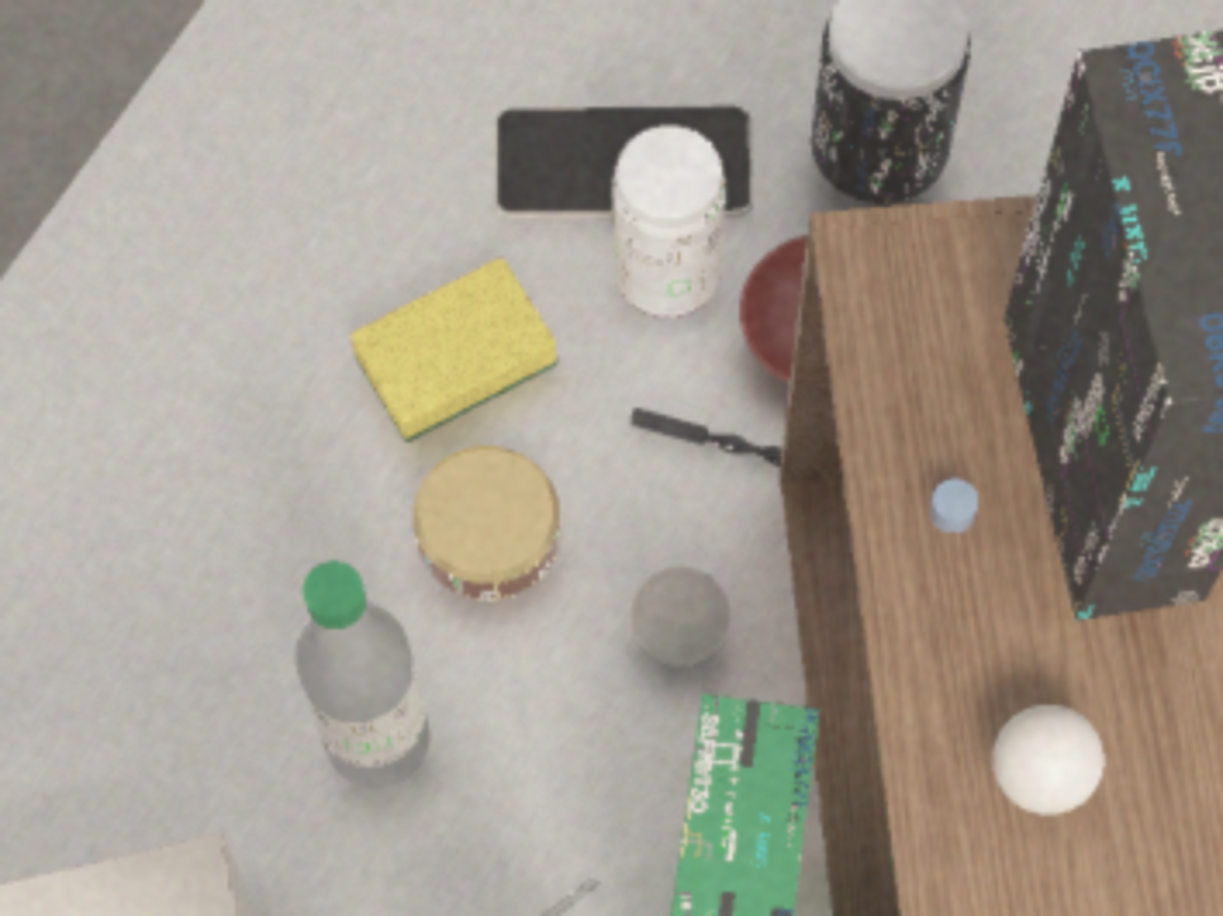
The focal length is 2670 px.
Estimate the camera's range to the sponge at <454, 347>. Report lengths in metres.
Estimated at 1.57 m.
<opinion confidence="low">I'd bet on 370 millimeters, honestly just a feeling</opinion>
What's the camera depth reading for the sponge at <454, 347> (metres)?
Its depth is about 1.57 m.
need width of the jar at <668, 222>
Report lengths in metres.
Roughly 0.06 m.
